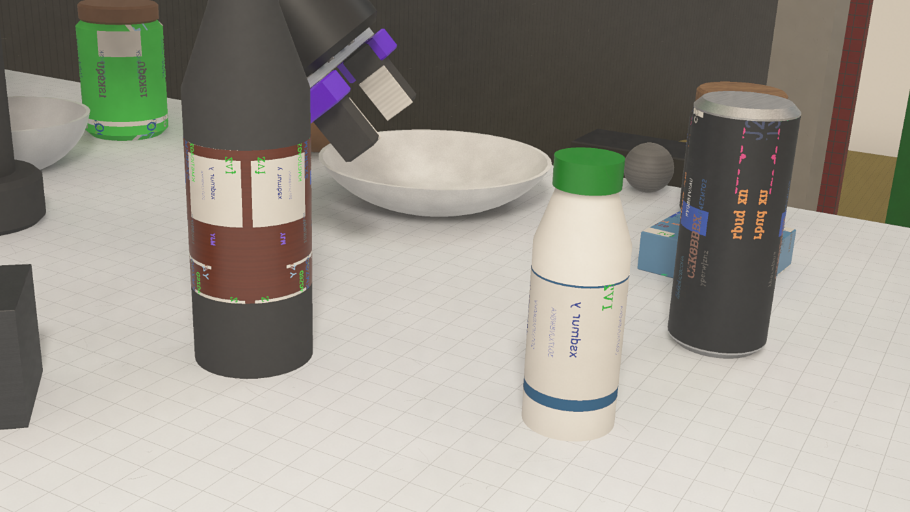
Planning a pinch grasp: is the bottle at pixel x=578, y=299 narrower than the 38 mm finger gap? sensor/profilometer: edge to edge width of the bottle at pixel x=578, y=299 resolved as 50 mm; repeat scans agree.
no

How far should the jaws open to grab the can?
61 mm

